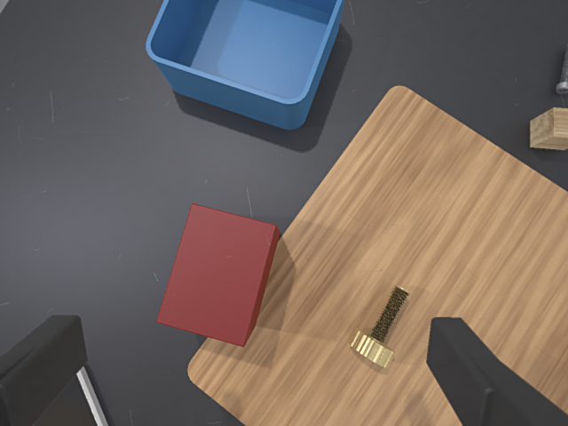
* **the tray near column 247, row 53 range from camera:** 0.27 m.
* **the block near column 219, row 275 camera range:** 0.19 m.
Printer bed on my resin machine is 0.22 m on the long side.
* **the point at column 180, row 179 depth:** 0.26 m.
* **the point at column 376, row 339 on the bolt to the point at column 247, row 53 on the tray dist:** 0.23 m.
